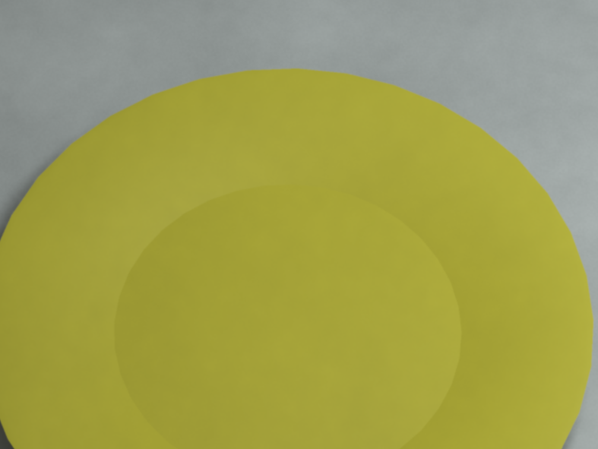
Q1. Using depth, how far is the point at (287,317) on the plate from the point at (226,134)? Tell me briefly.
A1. About 8.9 cm, straight-line.

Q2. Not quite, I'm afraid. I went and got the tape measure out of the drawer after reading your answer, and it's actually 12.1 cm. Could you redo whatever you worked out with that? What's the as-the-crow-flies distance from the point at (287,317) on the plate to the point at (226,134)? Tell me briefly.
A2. 12.1 cm

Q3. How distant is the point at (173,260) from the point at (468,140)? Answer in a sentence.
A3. It comes to 18 cm.

